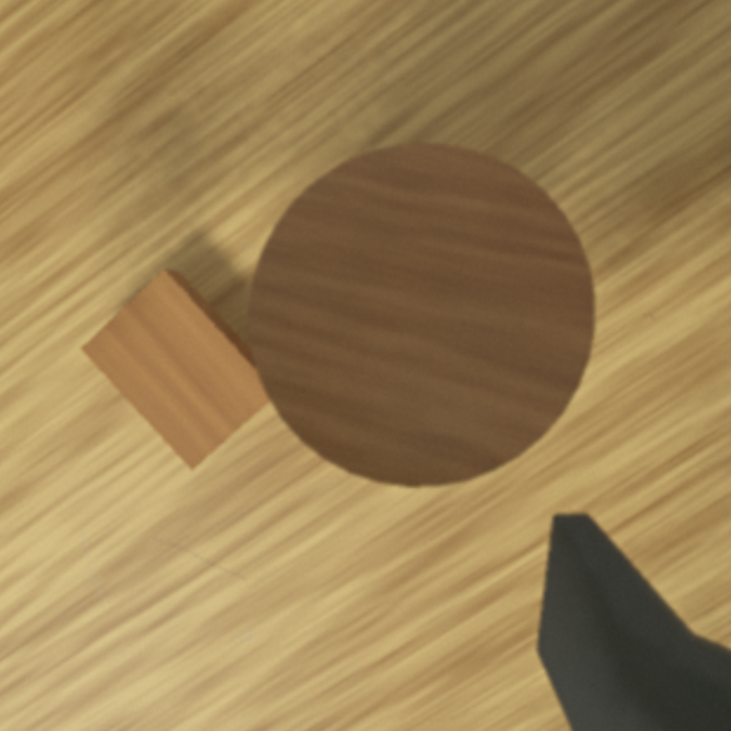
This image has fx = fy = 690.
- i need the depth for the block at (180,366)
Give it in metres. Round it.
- 0.16 m
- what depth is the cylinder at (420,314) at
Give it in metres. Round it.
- 0.1 m
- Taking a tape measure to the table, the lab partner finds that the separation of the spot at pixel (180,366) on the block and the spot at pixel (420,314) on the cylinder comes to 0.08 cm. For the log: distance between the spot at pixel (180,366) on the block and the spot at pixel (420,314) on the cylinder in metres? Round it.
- About 0.08 m, going by the photo. Is 0.08 cm a typo?
